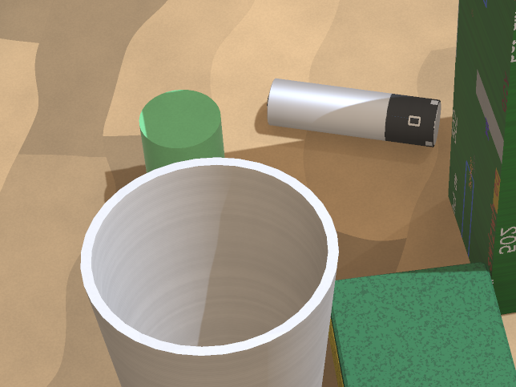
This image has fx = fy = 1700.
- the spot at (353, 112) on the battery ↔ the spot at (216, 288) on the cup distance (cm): 13.8
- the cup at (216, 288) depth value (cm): 53.3
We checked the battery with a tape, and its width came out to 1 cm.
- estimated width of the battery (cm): 1
